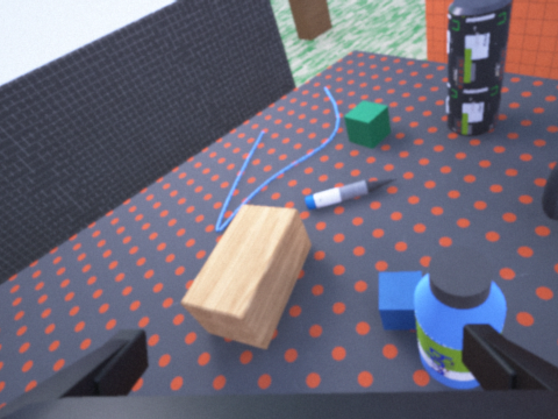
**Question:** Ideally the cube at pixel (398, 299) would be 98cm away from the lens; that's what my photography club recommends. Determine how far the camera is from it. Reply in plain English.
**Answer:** The cube at pixel (398, 299) has a depth from the camera of 25cm.

